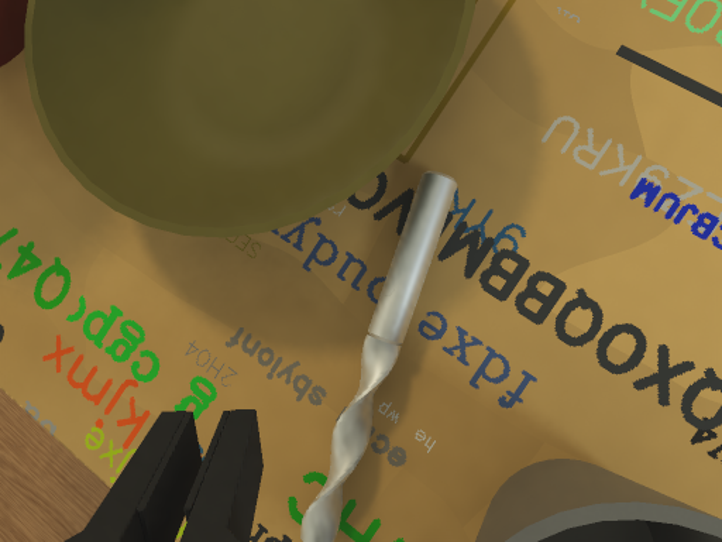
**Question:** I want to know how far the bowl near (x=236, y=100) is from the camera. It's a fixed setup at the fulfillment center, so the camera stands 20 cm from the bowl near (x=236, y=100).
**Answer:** 20 cm

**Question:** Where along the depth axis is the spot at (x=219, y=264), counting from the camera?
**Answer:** about 19.9 cm

